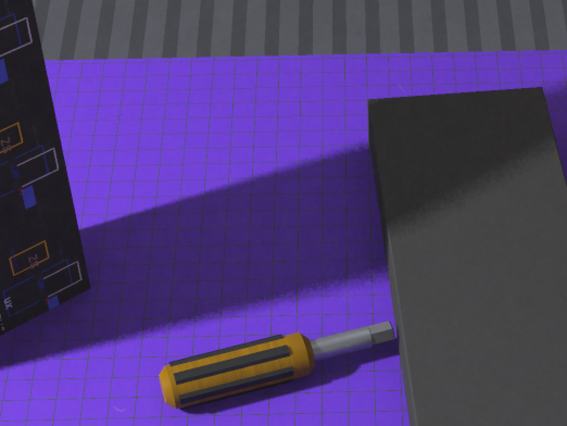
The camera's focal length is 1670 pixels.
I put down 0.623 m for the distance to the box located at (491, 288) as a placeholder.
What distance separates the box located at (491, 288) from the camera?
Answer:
0.673 m.
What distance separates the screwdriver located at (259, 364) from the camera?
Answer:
0.663 m.
